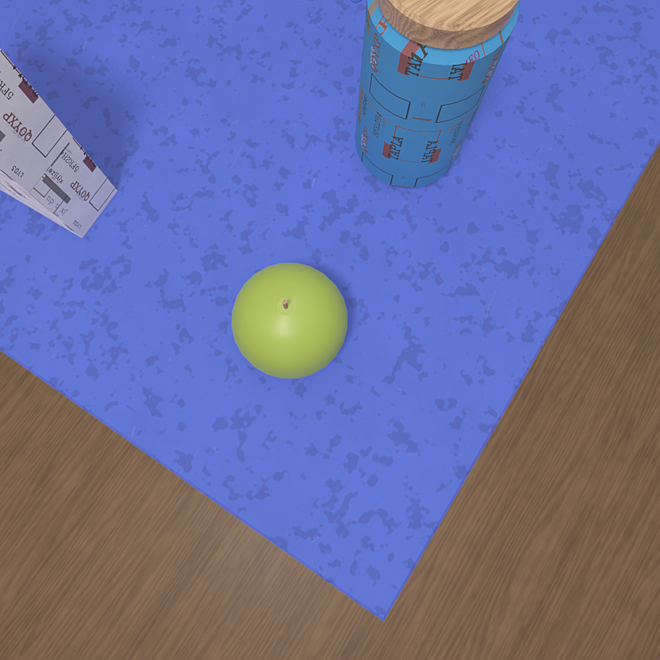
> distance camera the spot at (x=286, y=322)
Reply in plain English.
The spot at (x=286, y=322) has a depth from the camera of 29 centimeters.
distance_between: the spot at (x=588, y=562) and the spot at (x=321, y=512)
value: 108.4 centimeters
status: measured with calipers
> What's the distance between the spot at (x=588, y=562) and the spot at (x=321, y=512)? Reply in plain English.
A straight line from the spot at (x=588, y=562) to the spot at (x=321, y=512) would be 108.4 centimeters long.
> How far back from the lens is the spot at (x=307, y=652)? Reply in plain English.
Along the camera's viewing axis, the spot at (x=307, y=652) is 111.7 centimeters out.
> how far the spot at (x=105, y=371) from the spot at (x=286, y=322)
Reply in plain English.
From the spot at (x=105, y=371) to the spot at (x=286, y=322) it is 14.2 centimeters.
